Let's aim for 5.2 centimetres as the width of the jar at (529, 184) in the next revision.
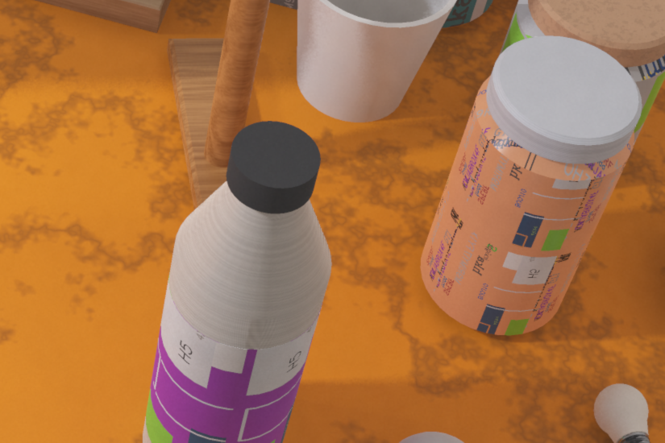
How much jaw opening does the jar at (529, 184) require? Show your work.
Distance from the camera ≈ 66.9 cm
Edges: (457, 152), (599, 218)
Size in the image = √((599 − 457)² + (218 − 152)²) = 157 px
Focal length ≈ 1610 px
Physical size = distance from the camera × size in the image ÷ focal length = 66.9 × 157 ÷ 1610 = 6.5 cm
